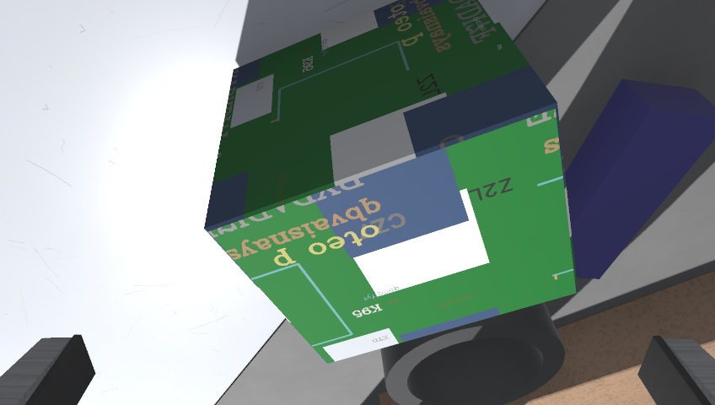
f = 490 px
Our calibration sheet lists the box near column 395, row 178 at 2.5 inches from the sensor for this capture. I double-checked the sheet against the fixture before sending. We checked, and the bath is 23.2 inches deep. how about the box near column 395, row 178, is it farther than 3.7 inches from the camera No.
